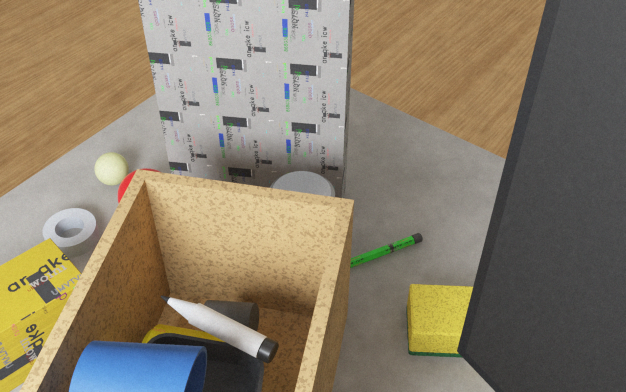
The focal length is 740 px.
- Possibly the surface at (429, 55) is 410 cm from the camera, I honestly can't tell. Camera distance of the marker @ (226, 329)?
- 59.5 cm.
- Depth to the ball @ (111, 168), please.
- The camera is 86.9 cm from the ball @ (111, 168).
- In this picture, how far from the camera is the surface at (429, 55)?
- 259.5 cm, roughly.
